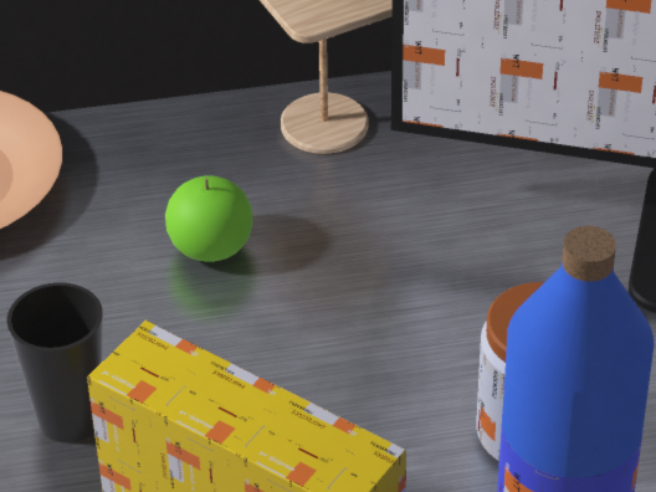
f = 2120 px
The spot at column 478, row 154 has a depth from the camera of 1.74 meters.
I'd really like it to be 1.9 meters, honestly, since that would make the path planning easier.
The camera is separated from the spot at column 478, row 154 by 1.74 meters.
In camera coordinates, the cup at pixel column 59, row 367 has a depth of 1.45 meters.
